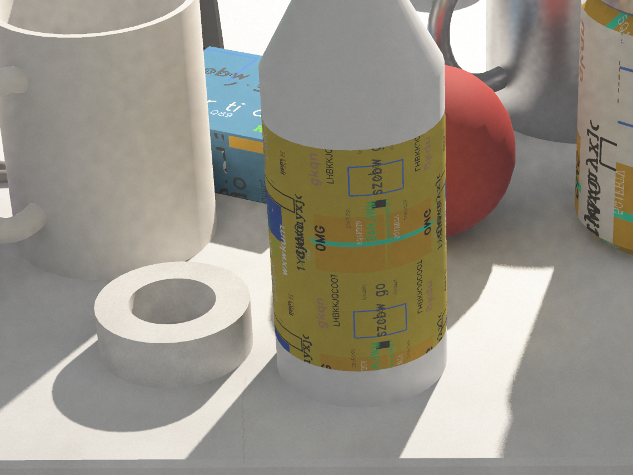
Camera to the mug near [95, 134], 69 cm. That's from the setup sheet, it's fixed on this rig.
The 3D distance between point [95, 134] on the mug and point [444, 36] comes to 17.6 cm.
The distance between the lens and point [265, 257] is 73.2 cm.
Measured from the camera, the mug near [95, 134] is 69 cm away.
